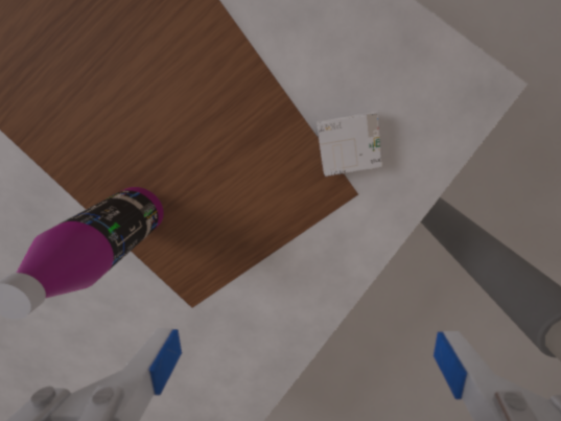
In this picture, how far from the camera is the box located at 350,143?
Roughly 0.321 m.
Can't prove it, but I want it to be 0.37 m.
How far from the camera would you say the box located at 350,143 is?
Roughly 0.321 m.
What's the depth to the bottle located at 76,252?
Roughly 0.258 m.
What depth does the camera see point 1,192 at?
Roughly 0.399 m.
